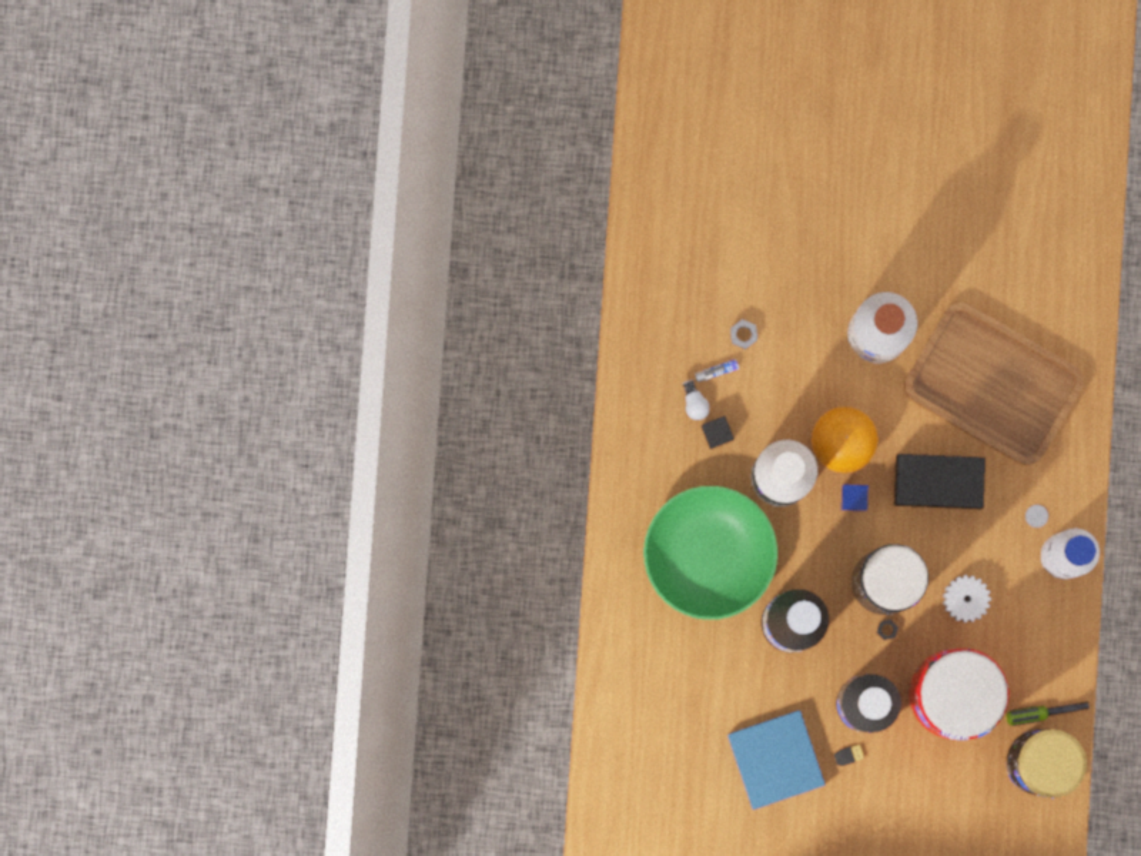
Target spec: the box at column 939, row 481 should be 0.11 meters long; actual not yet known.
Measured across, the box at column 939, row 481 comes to 0.05 meters.
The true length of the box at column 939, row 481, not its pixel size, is 0.09 meters.
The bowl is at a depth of 3.92 meters.
